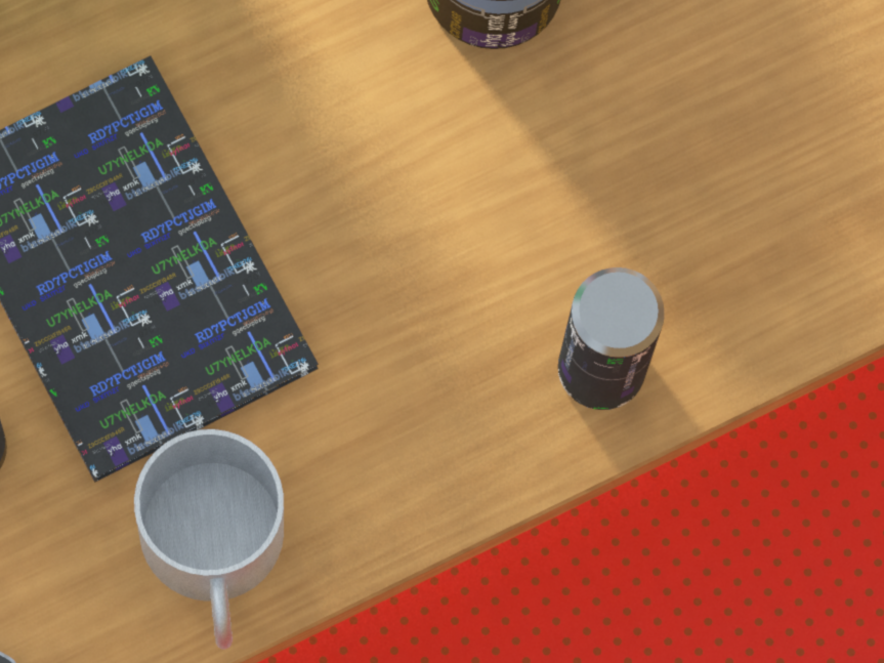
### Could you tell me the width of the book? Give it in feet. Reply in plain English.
I'd say 0.5 feet.

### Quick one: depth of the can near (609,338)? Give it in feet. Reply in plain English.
Close to 7.4 feet.

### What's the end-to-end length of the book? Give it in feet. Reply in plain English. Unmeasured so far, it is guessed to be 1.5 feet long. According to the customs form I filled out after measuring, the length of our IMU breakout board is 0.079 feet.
My estimate is 0.7 feet.

